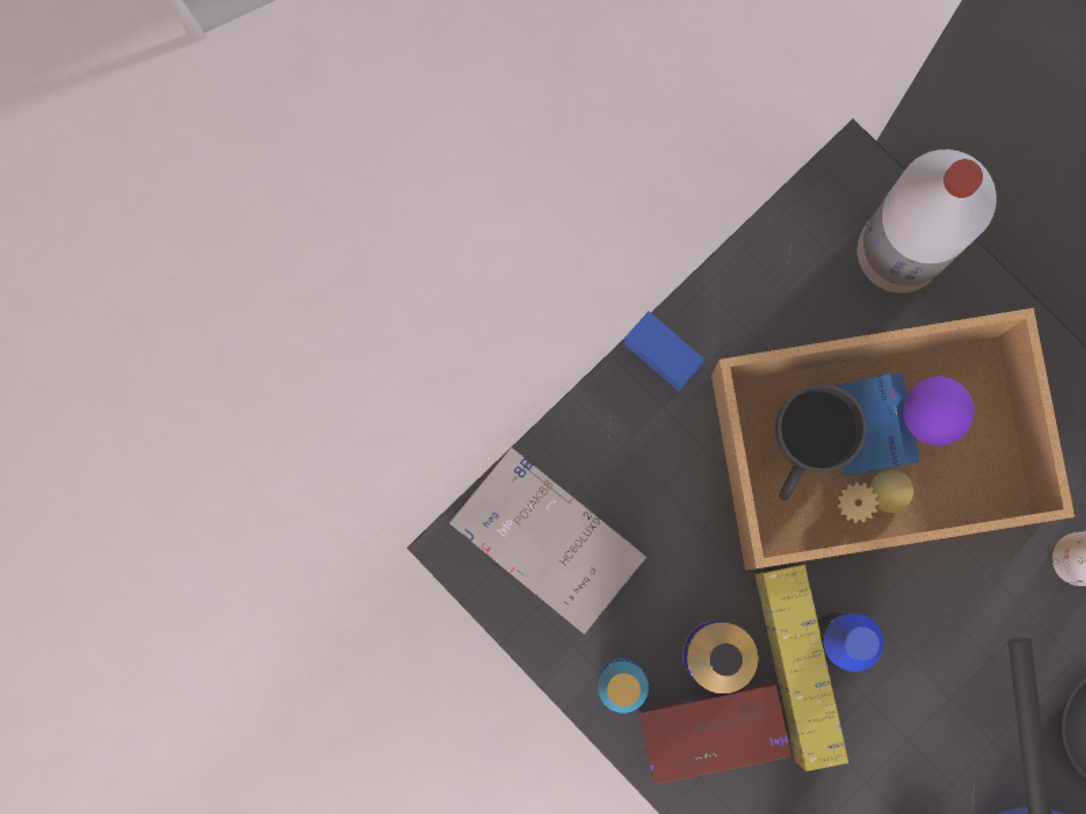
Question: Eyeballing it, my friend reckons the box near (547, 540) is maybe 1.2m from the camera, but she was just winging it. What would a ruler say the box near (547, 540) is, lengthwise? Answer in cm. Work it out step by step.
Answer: Distance ~ 168.6 cm
Opposite edges: (480, 486), (614, 594)
Apparent size = sqrt((614 - 480)**2 + (594 - 486)**2) = 172 px
Focal length ~ 1710 px
True size = distance * apparent size / focal length = 168.6 * 172 / 1710 = 17.0 cm
